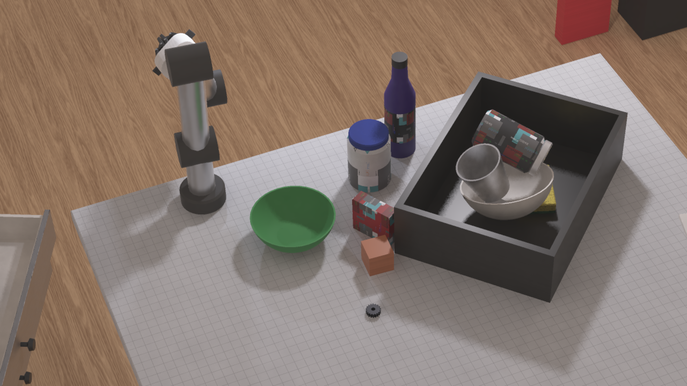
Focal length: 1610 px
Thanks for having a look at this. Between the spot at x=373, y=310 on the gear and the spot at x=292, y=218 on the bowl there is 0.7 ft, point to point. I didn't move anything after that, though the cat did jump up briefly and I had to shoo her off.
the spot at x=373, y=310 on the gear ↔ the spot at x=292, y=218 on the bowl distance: 0.7 ft
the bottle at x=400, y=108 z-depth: 7.9 ft
